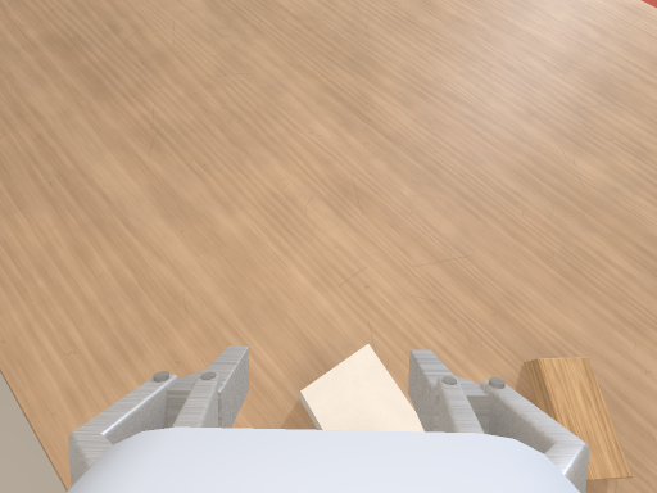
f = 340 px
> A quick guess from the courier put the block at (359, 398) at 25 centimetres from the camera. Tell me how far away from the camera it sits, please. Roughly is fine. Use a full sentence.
The distance between the lens and the block at (359, 398) is 21 centimetres.
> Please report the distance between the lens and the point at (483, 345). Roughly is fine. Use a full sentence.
The distance between the lens and the point at (483, 345) is 30 centimetres.
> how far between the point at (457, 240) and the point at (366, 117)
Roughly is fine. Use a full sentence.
The distance from the point at (457, 240) to the point at (366, 117) is 19 centimetres.
